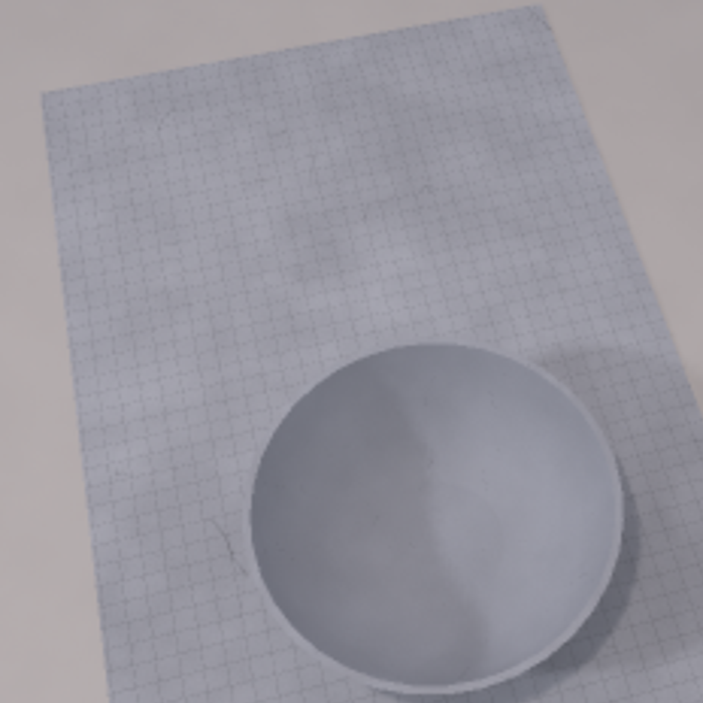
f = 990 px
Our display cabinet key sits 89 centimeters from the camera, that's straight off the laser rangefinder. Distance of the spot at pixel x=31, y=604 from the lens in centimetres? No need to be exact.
42
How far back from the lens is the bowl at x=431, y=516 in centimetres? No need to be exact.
42
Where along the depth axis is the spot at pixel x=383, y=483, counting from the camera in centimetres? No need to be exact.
43
